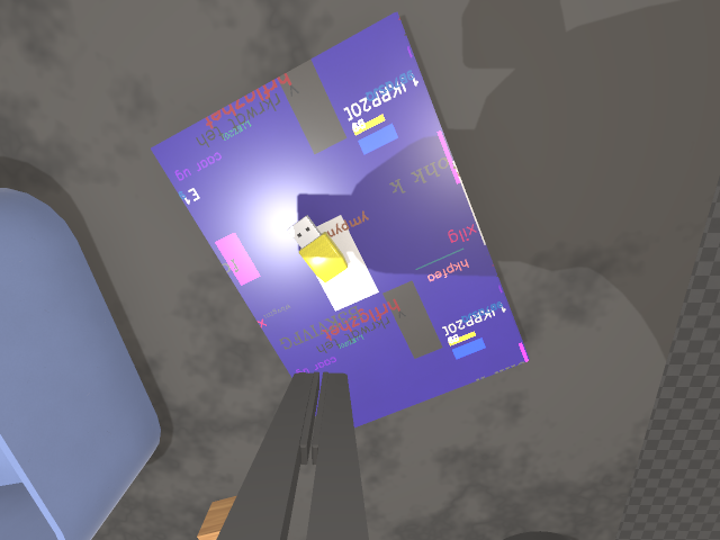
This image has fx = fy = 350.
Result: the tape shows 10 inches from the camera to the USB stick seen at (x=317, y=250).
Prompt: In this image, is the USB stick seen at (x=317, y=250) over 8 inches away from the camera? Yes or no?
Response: Yes

